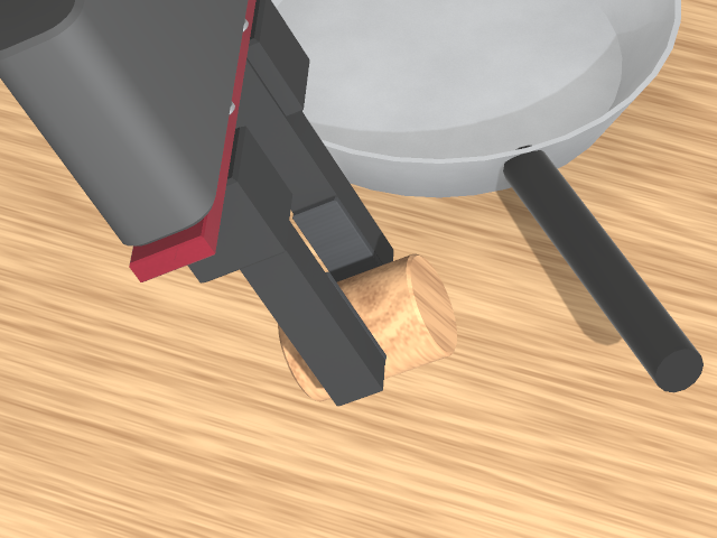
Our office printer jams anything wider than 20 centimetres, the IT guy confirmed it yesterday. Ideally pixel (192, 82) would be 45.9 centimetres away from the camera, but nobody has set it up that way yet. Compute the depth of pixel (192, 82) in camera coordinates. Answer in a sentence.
Seen from the camera, pixel (192, 82) lies at a depth of 58.5 centimetres.
